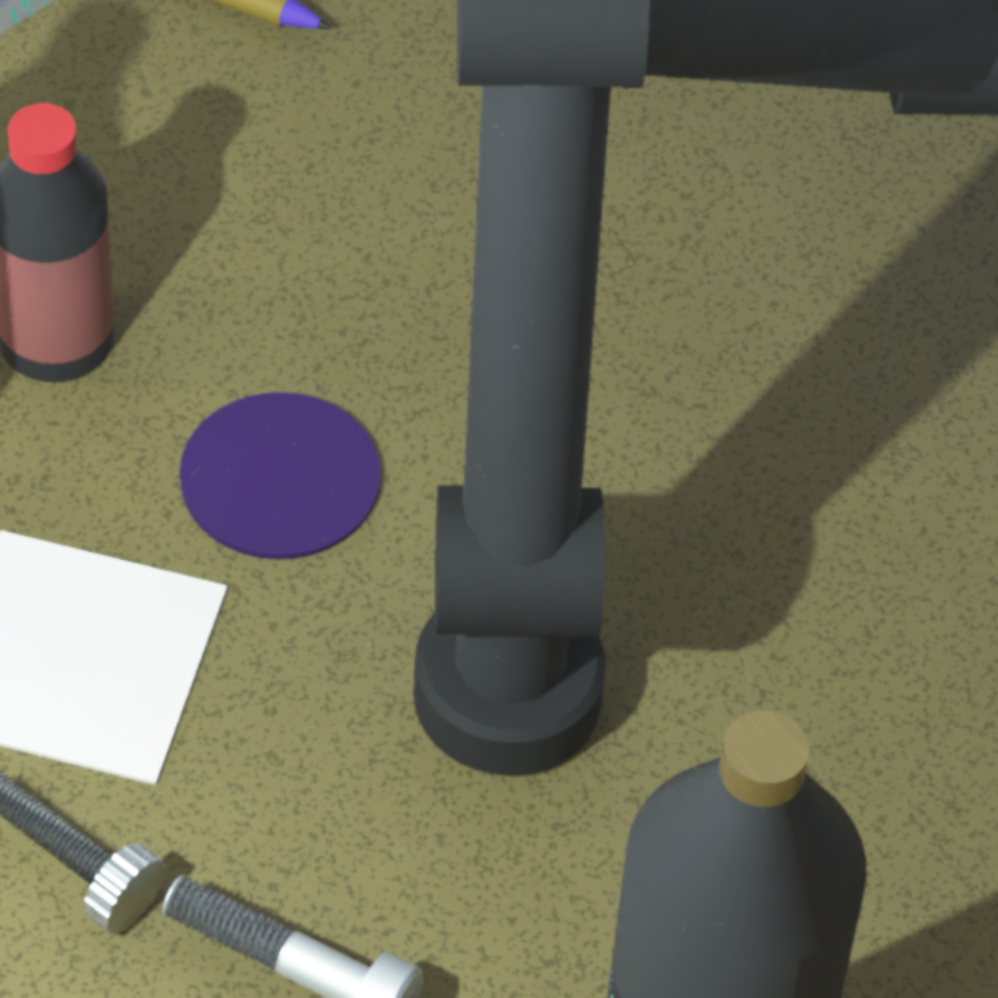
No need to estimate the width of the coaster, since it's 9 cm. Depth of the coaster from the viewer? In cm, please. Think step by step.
True size = 9.0 cm (as stated)
Edge pixels: (180, 475), (379, 475)
Size in the image = 379 - 180 = 199 px
Focal length ≈ 4150 px
Distance from the camera = focal length × true size / size in the image = 4150 × 9.0 / 199 = 187.7 cm
